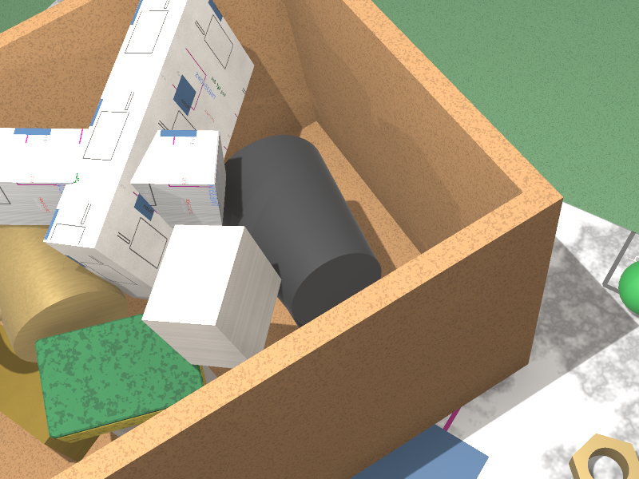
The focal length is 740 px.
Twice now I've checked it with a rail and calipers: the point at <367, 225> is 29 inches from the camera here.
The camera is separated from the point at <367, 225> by 29 inches.
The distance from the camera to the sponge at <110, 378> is 20.5 inches.
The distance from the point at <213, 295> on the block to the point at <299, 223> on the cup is 4.2 inches.
